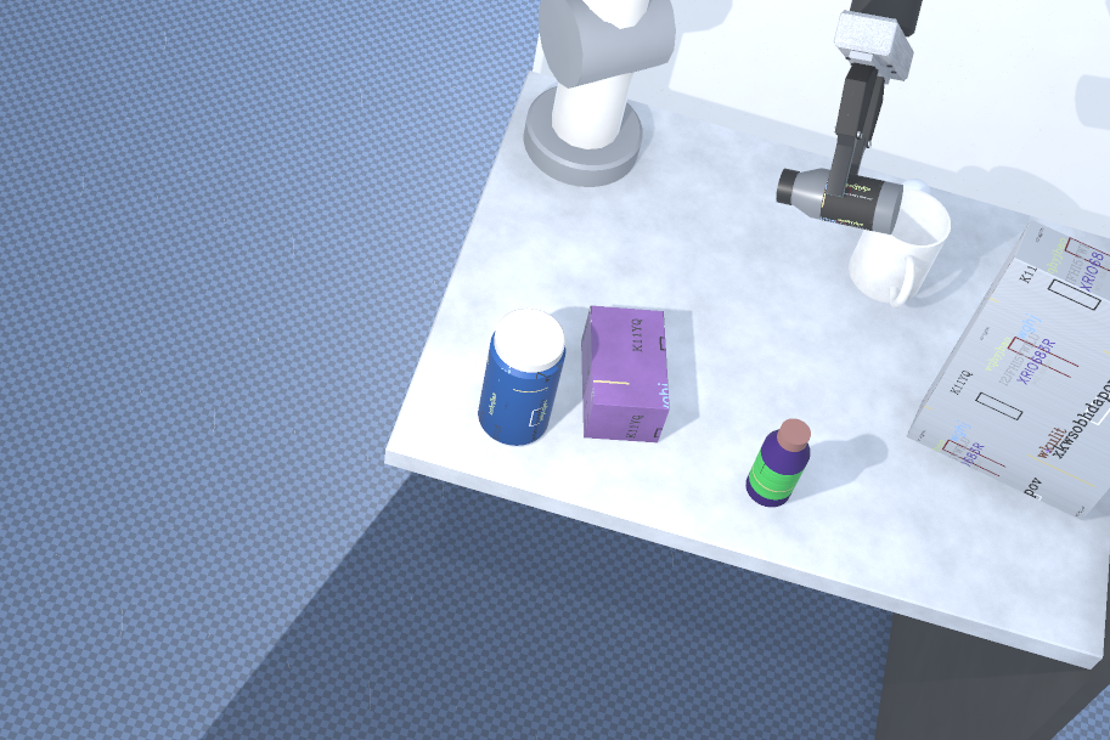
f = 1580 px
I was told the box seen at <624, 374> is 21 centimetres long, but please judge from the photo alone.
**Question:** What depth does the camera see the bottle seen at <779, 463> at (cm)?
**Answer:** roughly 152 centimetres

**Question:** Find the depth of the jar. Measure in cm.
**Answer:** roughly 148 centimetres

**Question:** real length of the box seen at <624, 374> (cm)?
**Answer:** roughly 14 centimetres

